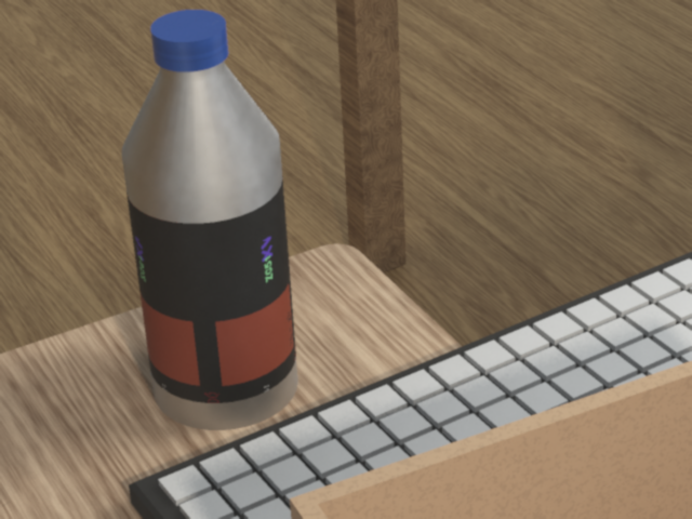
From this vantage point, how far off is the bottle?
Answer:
Approximately 70.8 cm.
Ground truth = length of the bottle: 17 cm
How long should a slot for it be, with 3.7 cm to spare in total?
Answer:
20.7 cm.
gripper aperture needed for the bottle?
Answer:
Approximately 5.9 cm.
